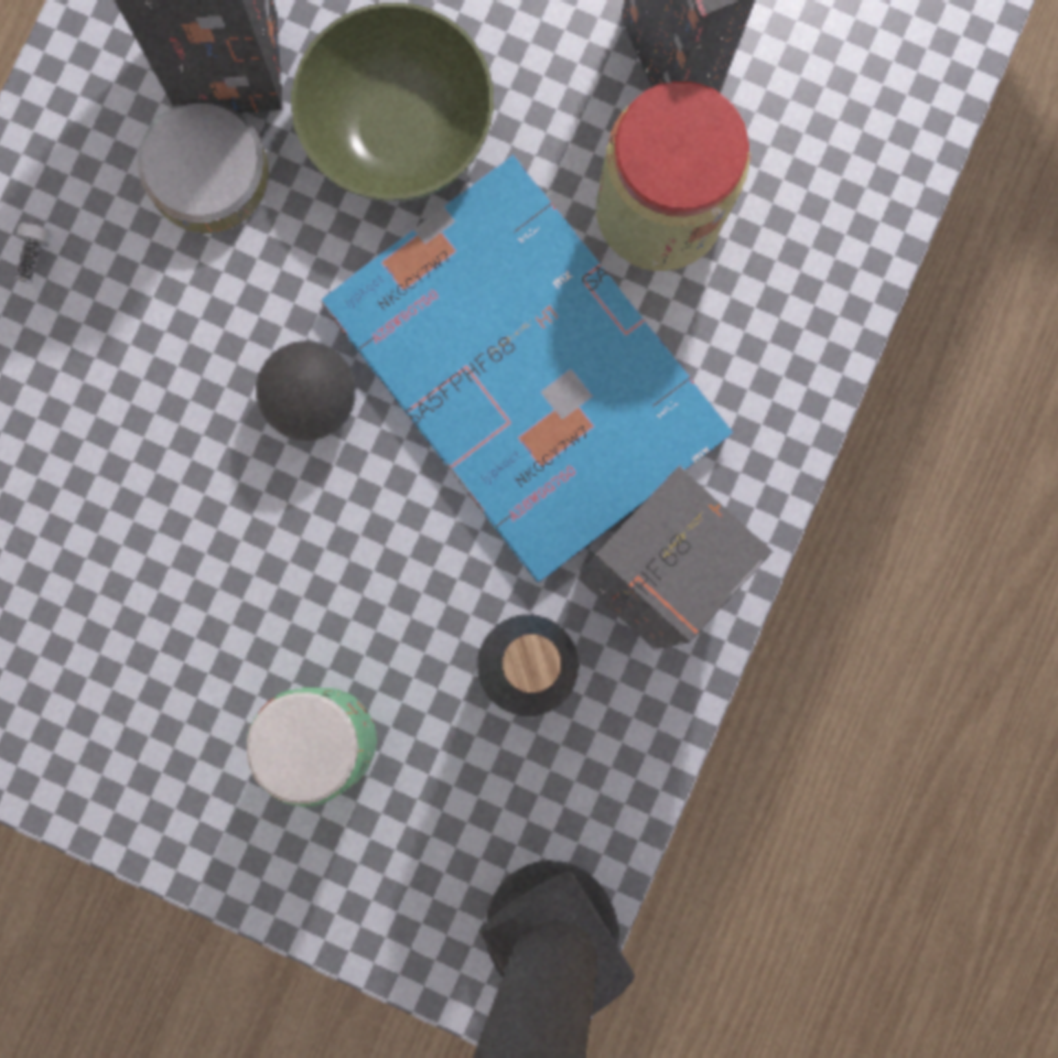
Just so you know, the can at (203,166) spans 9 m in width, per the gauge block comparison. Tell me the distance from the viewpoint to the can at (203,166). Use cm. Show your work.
9 m can't be right, so I'll go by the picture.
Physical size: about 9.0 cm
Edges: (156, 119), (250, 212)
Size in the image = sqrt((250 - 156)^2 + (212 - 119)^2) = 132 px
Focal length: about 1580 px
Depth = focal length * physical size / size in the image = 1580 * 9.0 / 132 = 107.7 cm
